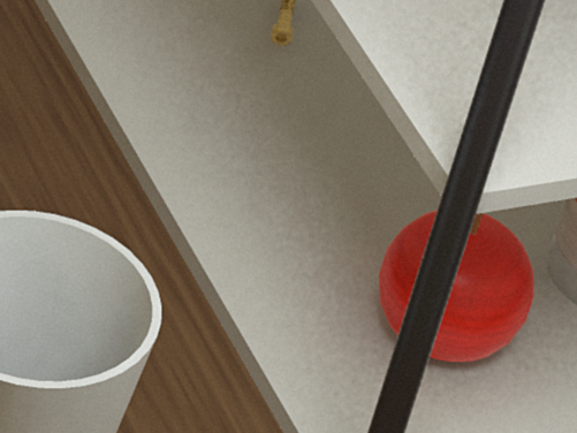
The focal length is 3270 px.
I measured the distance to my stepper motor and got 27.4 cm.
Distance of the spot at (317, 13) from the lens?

143.3 cm

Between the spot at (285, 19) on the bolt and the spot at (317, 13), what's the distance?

2.5 cm

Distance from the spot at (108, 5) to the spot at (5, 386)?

35.8 cm

